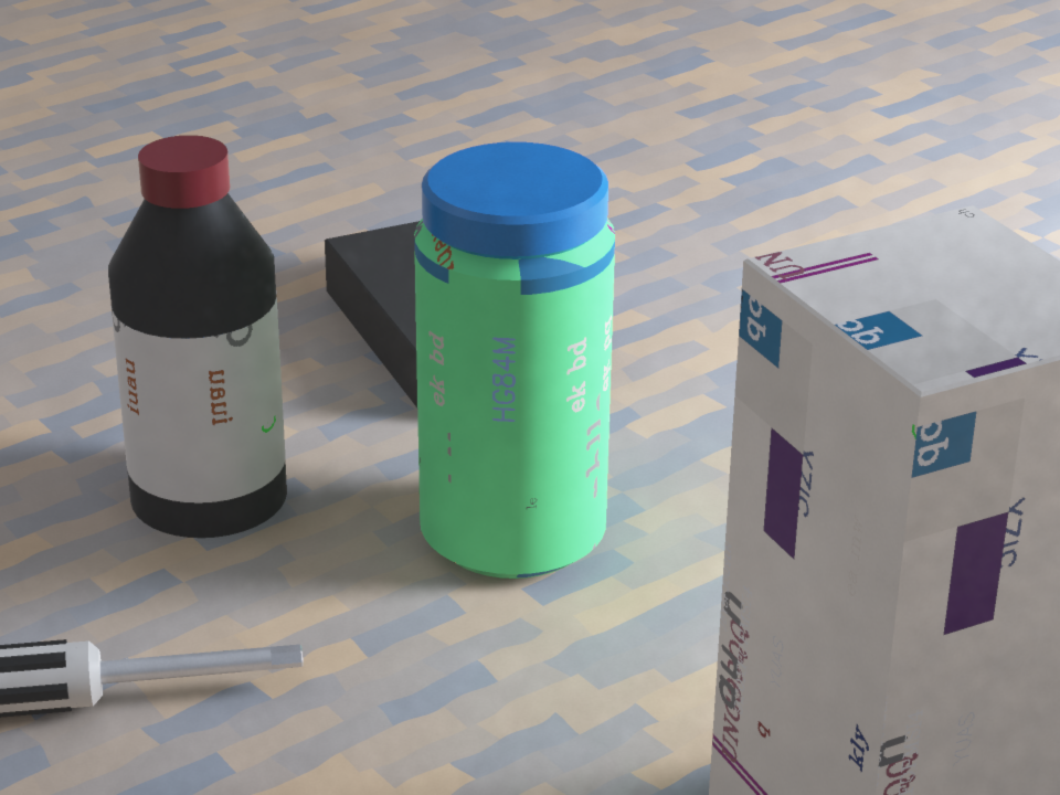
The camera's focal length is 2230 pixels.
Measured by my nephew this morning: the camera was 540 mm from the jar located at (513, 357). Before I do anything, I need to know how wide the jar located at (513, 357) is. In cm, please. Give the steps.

Distance from the camera = 54.0 cm (your figure)
Edges: (416, 359), (611, 359)
Size in pixels = 611 - 416 = 195 px
True size = distance from the camera * size in pixels / focal length = 54.0 * 195 / 2230 = 4.7 cm
